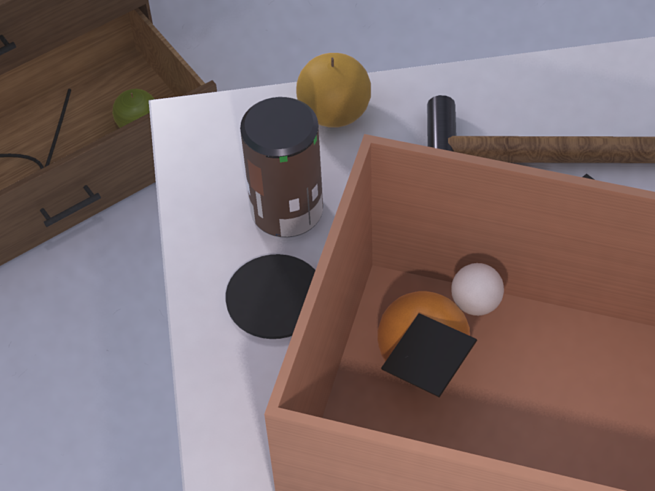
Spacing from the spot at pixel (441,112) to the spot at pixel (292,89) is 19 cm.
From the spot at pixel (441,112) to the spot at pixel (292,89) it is 19 cm.
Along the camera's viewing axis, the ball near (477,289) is 138 cm out.
